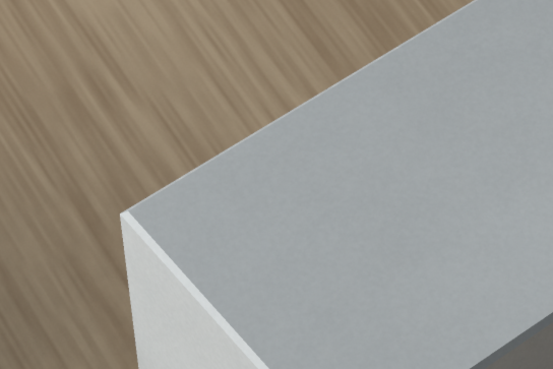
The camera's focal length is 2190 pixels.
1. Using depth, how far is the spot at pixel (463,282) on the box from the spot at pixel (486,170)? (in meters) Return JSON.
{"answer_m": 0.018}
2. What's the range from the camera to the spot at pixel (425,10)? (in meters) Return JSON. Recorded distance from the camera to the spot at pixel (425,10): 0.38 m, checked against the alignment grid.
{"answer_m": 0.38}
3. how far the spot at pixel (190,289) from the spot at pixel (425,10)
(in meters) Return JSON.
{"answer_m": 0.118}
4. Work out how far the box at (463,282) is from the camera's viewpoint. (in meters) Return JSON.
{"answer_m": 0.277}
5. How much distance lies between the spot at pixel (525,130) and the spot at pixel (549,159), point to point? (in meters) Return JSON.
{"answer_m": 0.006}
